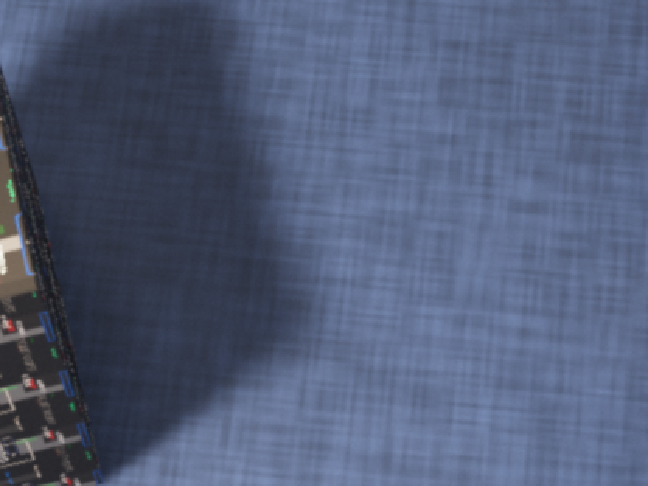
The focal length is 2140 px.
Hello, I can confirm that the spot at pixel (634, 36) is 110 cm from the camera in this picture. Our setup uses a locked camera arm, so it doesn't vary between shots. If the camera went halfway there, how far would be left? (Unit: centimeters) 55 cm
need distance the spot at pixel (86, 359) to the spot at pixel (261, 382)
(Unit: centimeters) 8.5 cm
